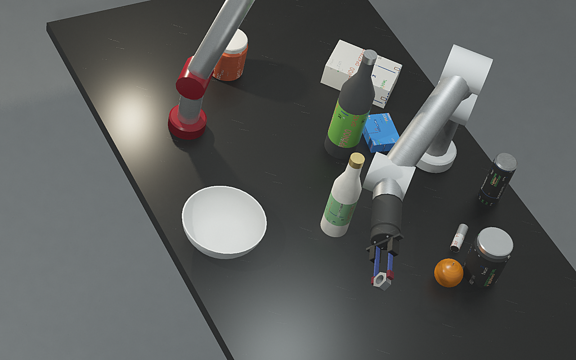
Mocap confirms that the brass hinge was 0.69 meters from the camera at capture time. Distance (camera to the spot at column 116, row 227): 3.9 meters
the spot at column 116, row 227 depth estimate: 3.9 meters
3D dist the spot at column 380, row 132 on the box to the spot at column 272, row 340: 0.7 meters
